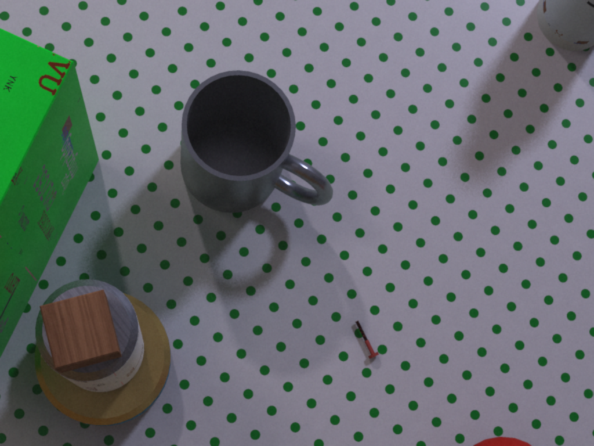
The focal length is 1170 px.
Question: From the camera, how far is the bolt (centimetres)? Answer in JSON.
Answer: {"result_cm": 78.5}

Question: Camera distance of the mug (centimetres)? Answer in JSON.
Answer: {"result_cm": 80.3}

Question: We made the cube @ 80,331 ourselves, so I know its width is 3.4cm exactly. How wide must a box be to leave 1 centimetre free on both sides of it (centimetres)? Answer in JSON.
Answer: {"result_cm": 5.4}

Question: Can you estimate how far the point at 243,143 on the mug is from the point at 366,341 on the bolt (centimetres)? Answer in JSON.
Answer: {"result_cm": 16.7}

